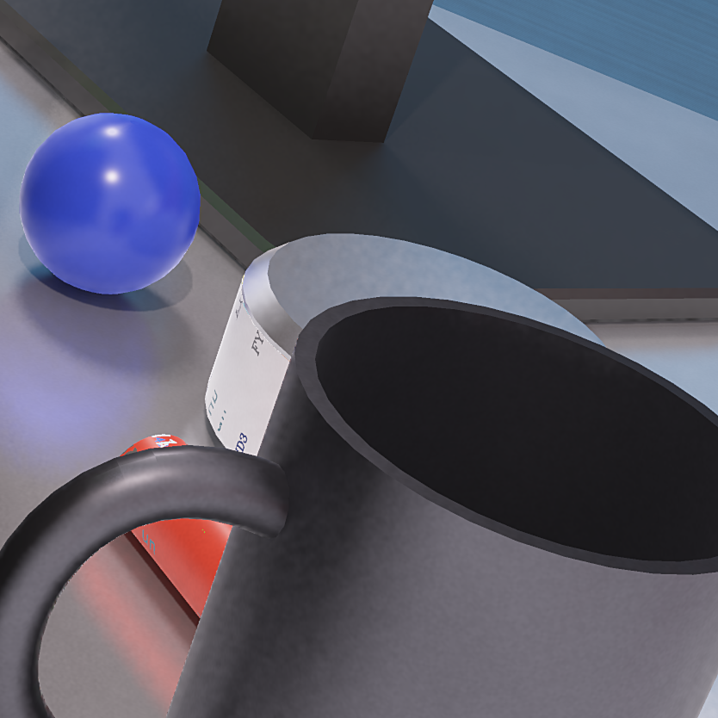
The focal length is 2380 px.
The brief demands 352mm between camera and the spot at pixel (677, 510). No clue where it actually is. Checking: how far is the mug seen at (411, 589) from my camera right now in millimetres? 308mm, roughly.
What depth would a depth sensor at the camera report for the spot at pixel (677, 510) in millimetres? Roughly 360mm from the viewpoint.
